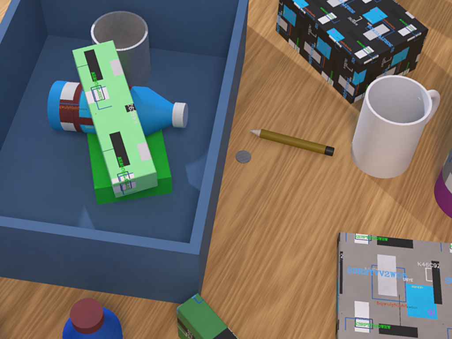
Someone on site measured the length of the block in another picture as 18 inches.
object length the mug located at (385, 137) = 5.2 inches
